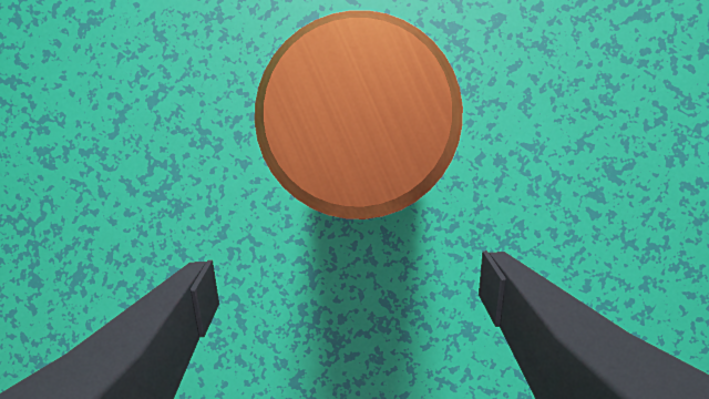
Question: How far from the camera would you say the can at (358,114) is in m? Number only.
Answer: 0.132

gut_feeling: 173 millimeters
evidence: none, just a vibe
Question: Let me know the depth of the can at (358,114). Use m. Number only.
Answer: 0.132

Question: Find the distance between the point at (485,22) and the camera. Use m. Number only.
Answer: 0.25

